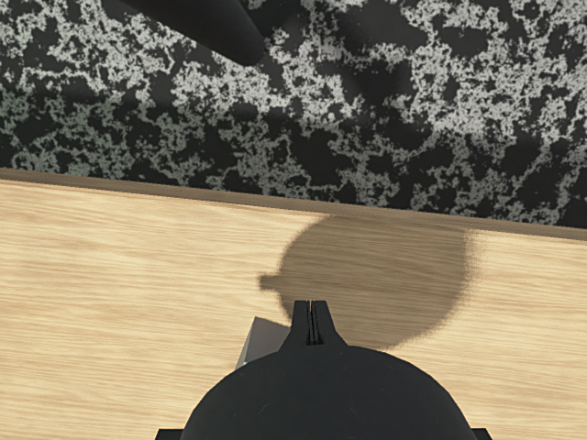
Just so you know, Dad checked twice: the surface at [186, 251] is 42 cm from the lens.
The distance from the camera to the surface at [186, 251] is 42 cm.
